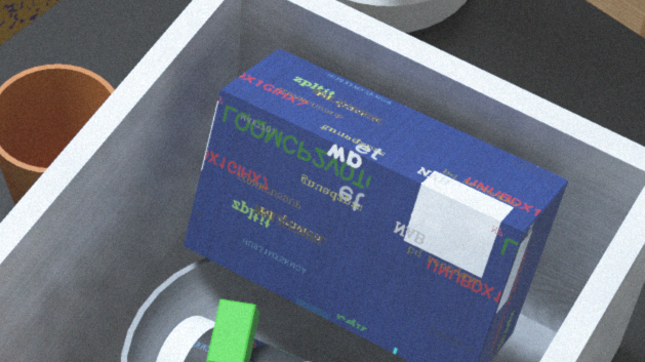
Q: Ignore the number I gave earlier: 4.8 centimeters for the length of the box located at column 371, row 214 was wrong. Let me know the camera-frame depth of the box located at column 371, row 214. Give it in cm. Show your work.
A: Real span: about 17.7 cm
Edges: (207, 143), (528, 290)
Apparent span = sqrt((528 - 207)^2 + (290 - 143)^2) = 353 px
Focal length: about 1770 px
Depth = focal length * real span / apparent span = 1770 * 17.7 / 353 = 88.8 cm
